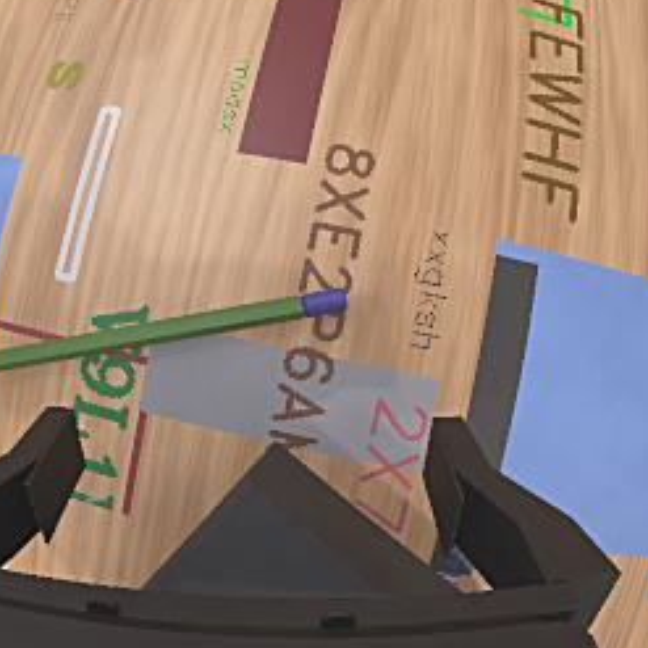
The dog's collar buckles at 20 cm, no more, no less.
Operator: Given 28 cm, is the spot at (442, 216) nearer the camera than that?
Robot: Yes
